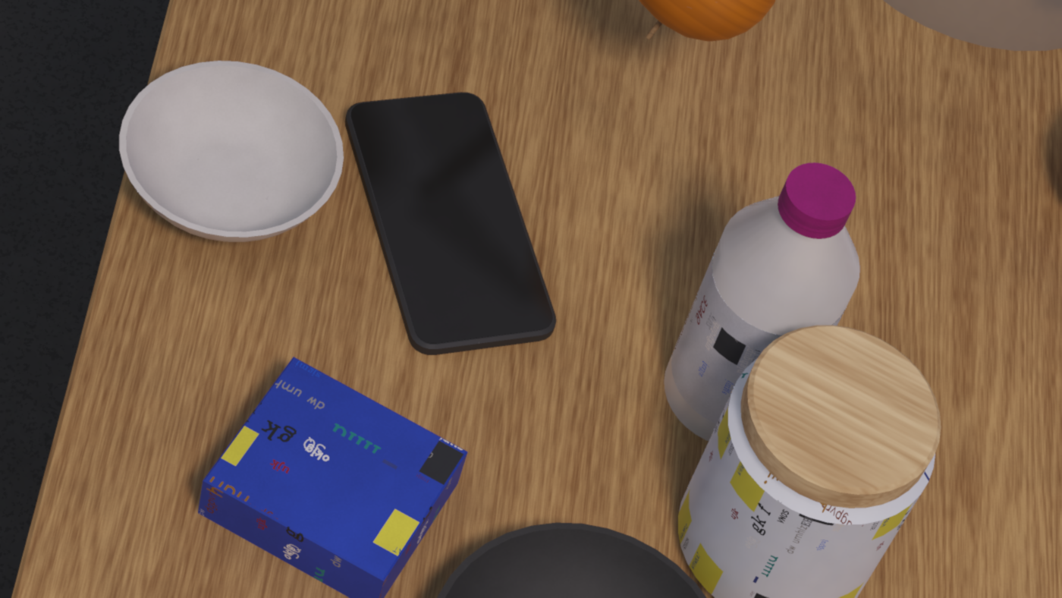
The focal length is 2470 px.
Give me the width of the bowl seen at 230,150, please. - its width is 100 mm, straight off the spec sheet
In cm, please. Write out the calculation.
Actual size = 10.0 cm (given)
So the width is 10.0 cm.
